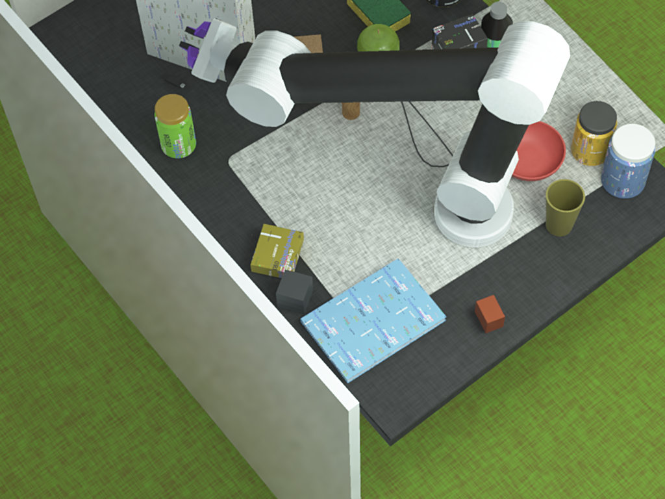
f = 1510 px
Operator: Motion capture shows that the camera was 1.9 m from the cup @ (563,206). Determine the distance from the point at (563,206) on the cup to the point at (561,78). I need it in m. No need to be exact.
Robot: 0.2
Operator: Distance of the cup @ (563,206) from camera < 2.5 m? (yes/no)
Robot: yes
